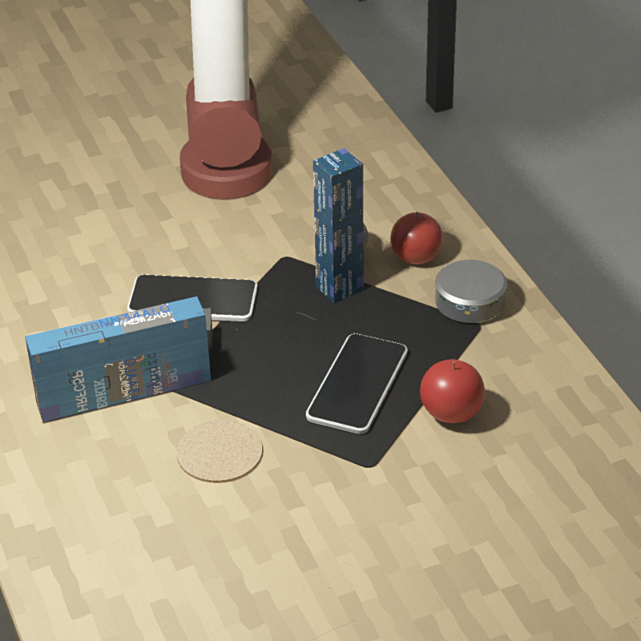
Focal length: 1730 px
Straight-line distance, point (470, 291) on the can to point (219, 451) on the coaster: 37 centimeters.
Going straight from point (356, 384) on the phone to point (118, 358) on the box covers 27 centimeters.
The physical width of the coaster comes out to 9 centimeters.
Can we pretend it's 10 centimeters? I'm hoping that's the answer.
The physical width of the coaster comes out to 9 centimeters.
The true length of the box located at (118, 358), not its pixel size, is 19 centimeters.
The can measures 8 centimeters across.
